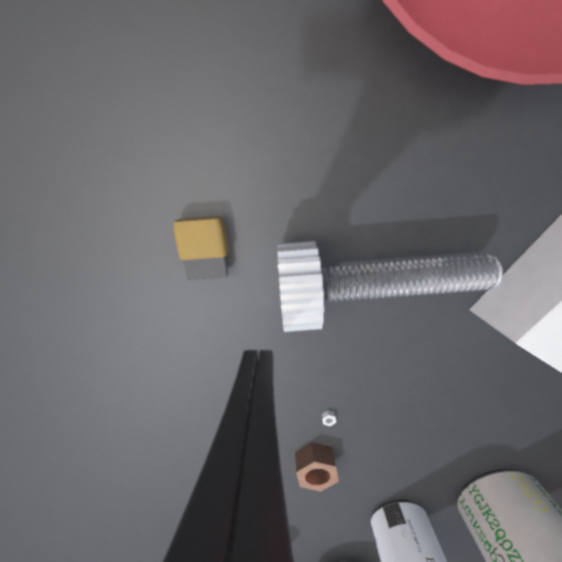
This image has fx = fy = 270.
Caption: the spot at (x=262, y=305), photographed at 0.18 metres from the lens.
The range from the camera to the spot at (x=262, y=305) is 0.18 metres.
